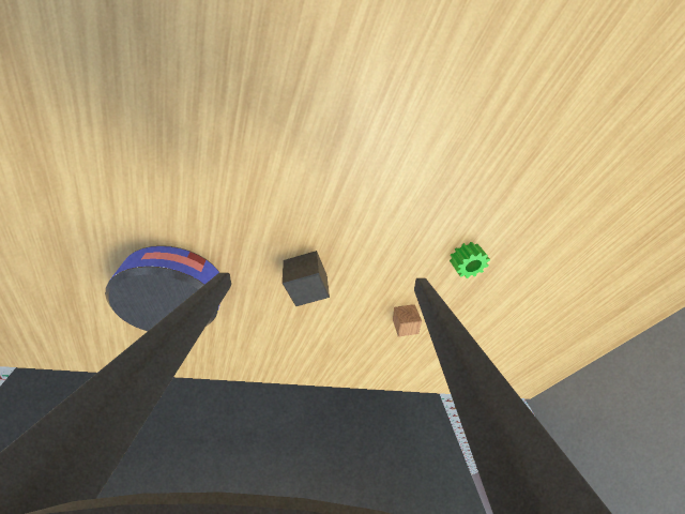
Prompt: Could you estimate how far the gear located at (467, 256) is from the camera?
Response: 26.6 cm.

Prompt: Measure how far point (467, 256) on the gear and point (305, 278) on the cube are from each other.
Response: 15.9 cm.

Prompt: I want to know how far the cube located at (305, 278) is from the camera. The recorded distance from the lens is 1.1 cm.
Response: 1.1 cm can't be right. It looks like about 23.2 cm.

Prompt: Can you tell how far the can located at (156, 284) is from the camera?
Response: 21.3 cm.

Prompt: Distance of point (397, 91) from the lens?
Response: 18 cm.

